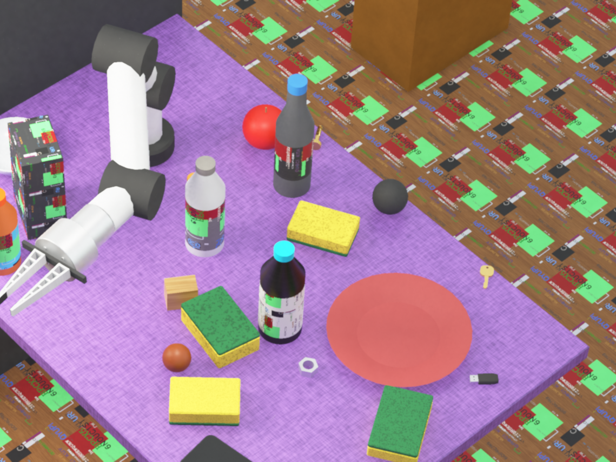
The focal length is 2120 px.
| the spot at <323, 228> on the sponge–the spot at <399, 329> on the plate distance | 0.21 metres |
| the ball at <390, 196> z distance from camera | 3.3 metres |
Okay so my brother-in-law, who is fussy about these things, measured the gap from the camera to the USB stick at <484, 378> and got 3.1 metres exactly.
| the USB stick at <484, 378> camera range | 3.1 metres |
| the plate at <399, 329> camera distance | 3.16 metres |
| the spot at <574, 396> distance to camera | 3.91 metres |
